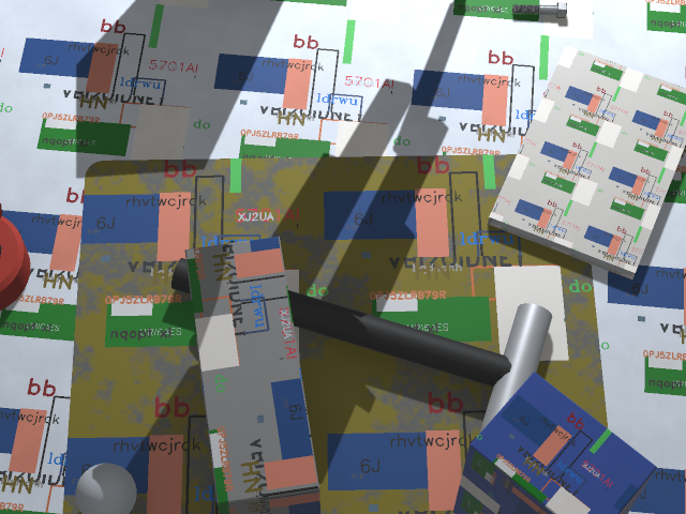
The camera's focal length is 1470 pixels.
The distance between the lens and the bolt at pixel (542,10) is 1.245 meters.
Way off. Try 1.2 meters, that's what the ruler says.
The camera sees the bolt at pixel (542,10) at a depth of 1.2 meters.
